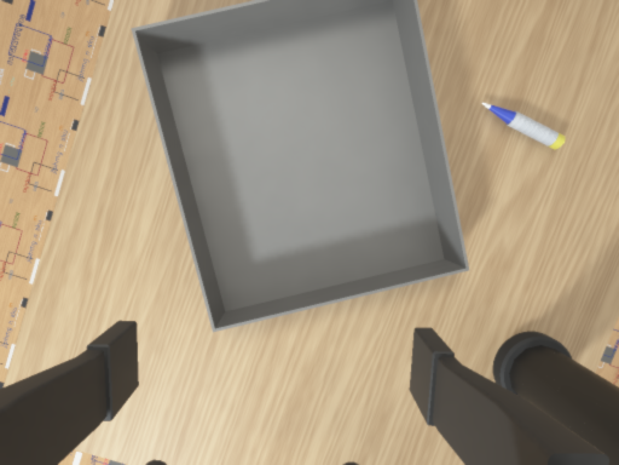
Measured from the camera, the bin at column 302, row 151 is 17 in away.
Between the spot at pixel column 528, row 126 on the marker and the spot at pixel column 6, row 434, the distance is 19.3 in.
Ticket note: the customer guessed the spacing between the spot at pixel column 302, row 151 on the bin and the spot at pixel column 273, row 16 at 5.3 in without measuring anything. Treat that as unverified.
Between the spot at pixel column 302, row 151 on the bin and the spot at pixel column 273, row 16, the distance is 5.5 in.
